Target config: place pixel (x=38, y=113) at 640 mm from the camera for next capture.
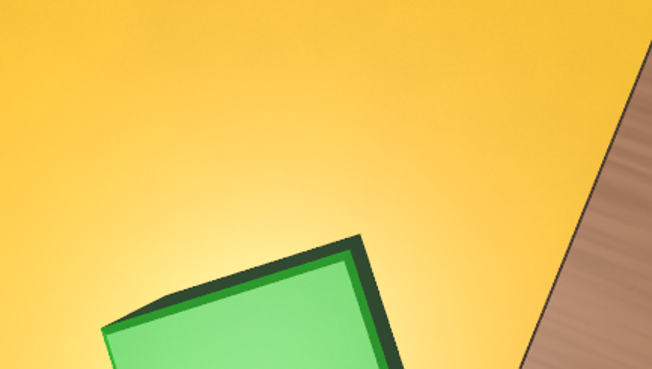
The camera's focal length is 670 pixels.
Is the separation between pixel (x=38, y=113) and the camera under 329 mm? Yes.
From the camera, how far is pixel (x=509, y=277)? Around 158 mm.
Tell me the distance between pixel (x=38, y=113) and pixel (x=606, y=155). Around 140 mm.
